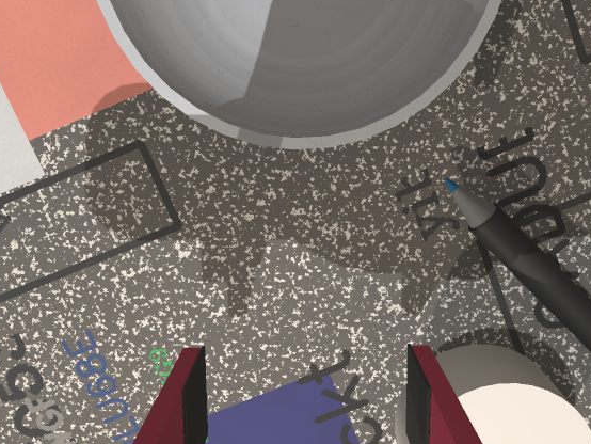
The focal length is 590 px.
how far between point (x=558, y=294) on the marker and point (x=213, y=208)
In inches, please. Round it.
Estimated: 4 inches.

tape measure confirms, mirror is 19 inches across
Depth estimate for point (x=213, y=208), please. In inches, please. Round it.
The camera is 7 inches from point (x=213, y=208).

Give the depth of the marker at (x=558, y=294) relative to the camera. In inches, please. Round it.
7 inches.

